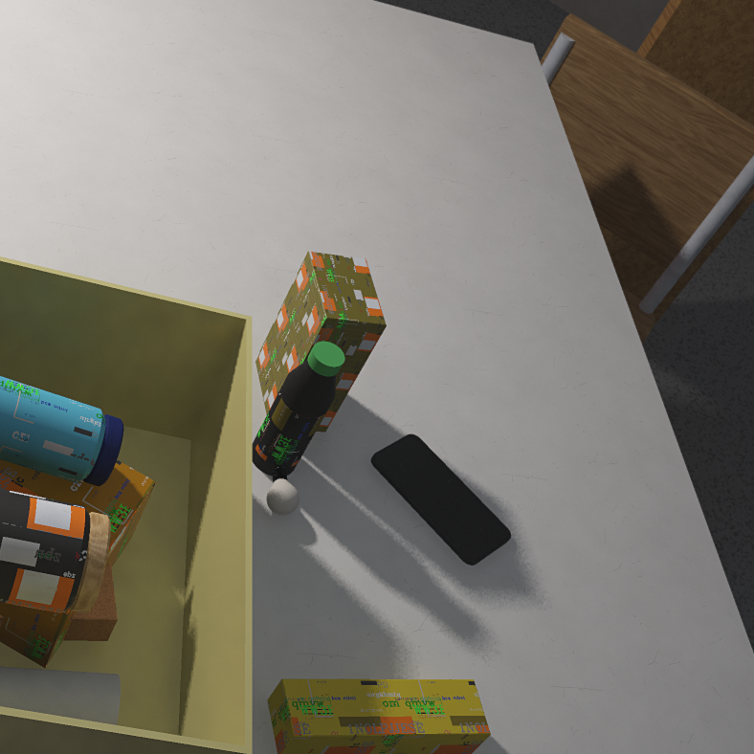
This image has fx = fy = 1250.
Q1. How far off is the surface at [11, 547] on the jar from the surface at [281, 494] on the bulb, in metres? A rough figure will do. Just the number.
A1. 0.34

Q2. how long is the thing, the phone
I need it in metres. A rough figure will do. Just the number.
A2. 0.14

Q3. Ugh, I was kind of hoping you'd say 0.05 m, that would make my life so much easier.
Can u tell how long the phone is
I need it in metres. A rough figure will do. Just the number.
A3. 0.14

